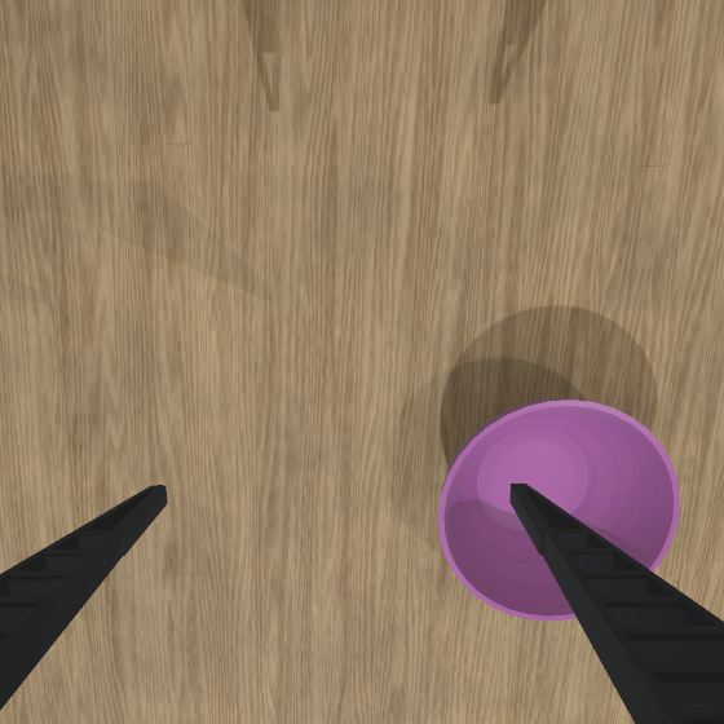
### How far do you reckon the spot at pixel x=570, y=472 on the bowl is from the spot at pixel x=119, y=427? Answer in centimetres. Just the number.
26.1

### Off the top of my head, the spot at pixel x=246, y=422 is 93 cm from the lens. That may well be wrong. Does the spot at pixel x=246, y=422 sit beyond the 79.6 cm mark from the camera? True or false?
False.

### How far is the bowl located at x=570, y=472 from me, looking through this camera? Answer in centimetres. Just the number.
30

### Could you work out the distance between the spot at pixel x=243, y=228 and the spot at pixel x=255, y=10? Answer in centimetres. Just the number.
10.3

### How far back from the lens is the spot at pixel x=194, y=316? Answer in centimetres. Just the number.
28.5

